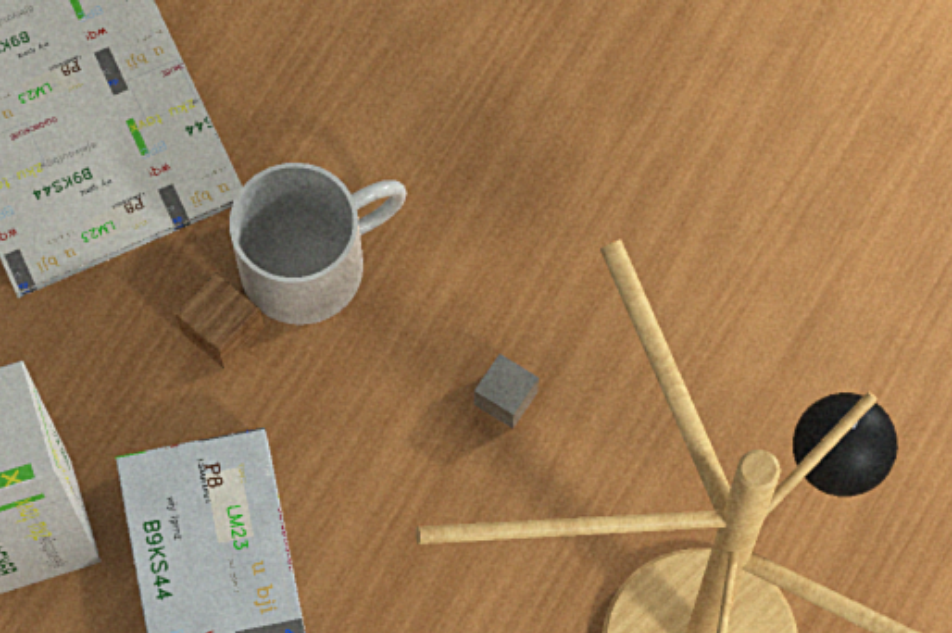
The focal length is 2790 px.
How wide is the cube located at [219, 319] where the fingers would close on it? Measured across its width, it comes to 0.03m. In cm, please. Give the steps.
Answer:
Physical size ~ 3.0 cm (given)
Answer: 3.0 cm
